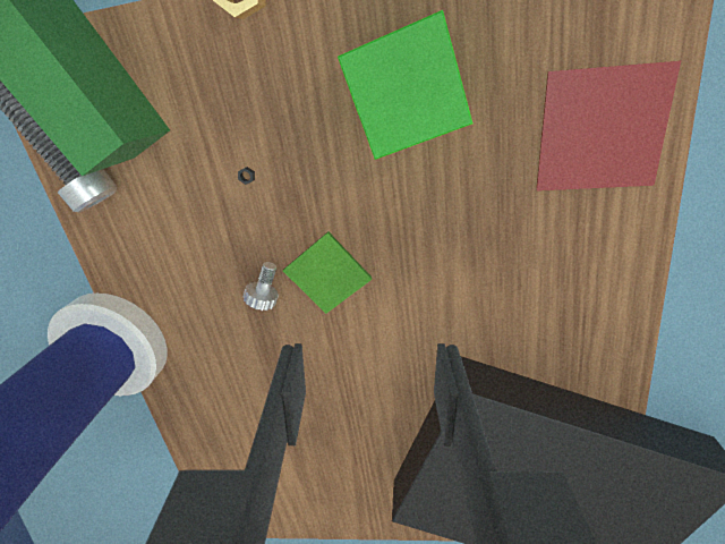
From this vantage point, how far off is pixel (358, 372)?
34.5 centimeters
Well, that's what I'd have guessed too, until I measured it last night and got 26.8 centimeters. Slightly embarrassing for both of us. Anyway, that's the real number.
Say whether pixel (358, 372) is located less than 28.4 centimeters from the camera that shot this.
yes
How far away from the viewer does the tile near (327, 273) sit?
23.6 centimeters
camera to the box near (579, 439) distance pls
23.1 centimeters
